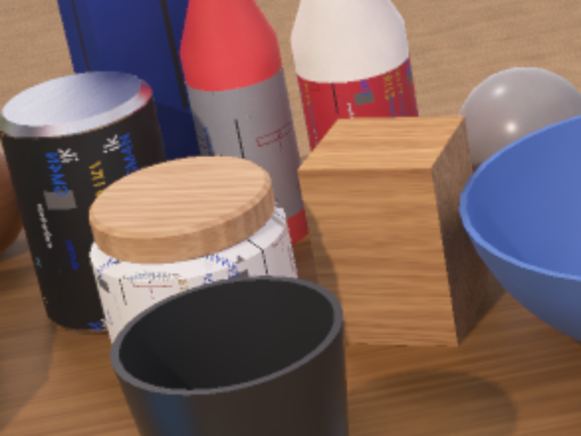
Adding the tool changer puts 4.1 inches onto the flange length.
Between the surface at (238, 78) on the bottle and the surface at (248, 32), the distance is 0.9 inches.
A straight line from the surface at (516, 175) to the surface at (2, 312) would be 10.7 inches long.
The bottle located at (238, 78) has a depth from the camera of 33.4 inches.
